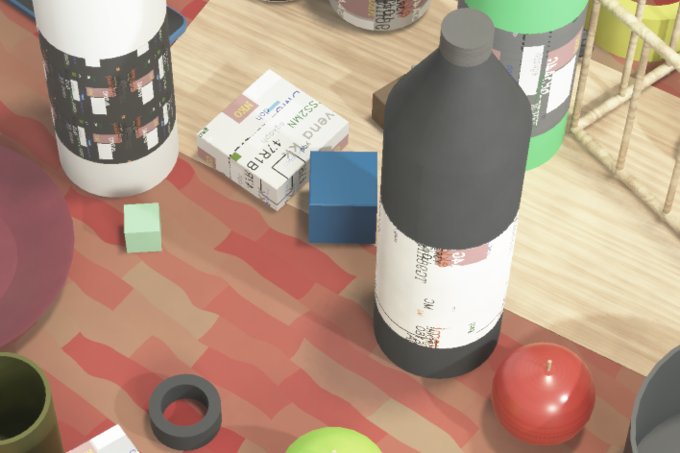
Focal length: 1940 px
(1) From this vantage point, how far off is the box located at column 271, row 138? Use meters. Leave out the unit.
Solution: 1.4
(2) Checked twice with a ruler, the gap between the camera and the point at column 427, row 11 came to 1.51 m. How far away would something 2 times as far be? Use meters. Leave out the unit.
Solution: 3.02
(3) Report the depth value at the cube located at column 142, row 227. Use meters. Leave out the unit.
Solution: 1.36
